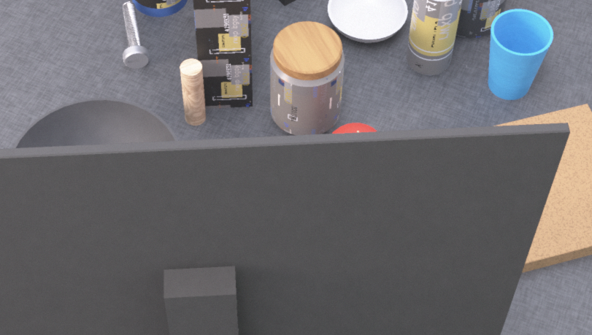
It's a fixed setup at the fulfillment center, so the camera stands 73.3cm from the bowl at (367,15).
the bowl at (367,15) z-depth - 73.3cm
